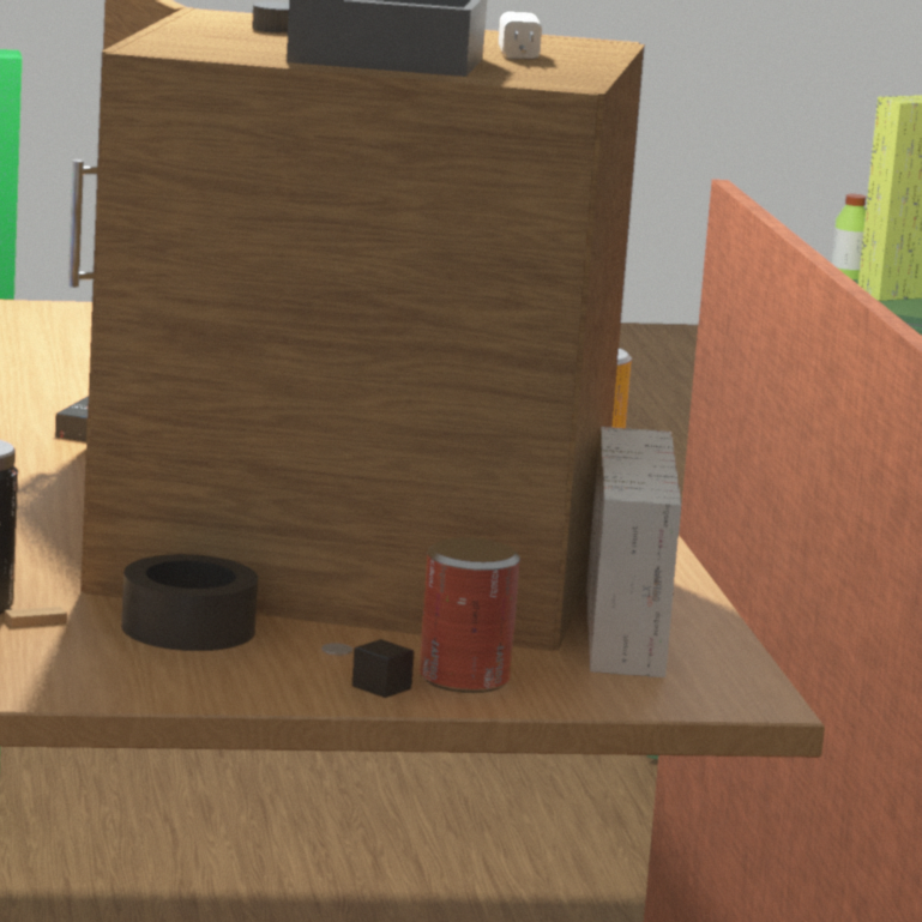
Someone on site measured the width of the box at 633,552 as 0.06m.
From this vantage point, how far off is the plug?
That's 2.4m.

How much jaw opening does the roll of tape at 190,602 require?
0.09m

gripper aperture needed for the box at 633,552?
0.06m wide.

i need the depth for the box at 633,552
The depth is 2.31m.

